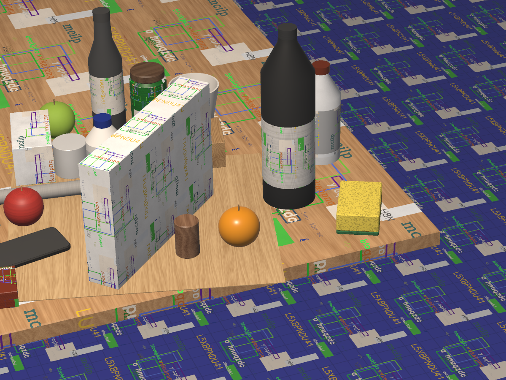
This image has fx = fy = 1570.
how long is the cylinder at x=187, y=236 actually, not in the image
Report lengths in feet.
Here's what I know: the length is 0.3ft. From what you told me, 0.3ft.
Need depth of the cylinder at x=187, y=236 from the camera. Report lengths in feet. 10.6ft from the camera.
